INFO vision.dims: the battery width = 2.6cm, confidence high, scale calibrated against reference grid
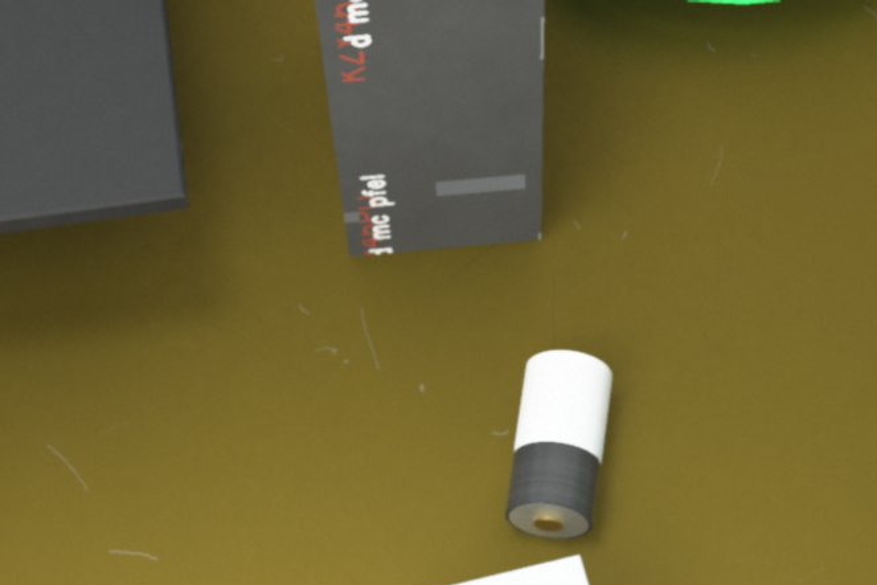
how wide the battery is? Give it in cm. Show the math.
True size = 2.6 cm (given)
Answer: 2.6 cm
